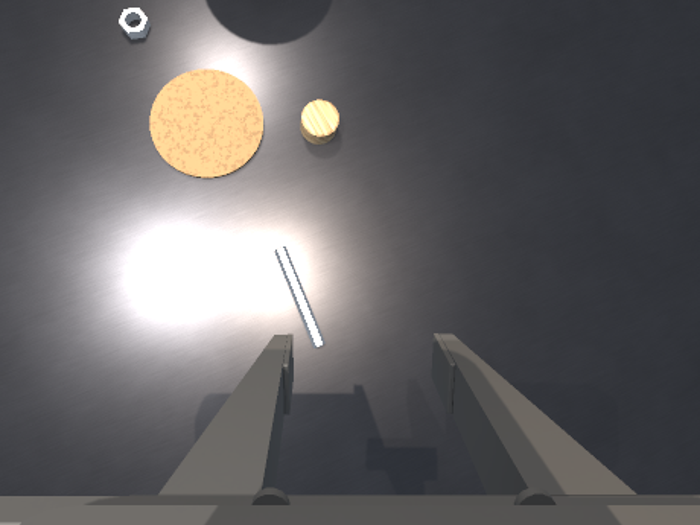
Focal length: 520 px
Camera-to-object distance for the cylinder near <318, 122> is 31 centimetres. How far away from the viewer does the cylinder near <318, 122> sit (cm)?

31 cm

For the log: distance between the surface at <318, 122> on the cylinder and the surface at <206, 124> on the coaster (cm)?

approx. 7 cm

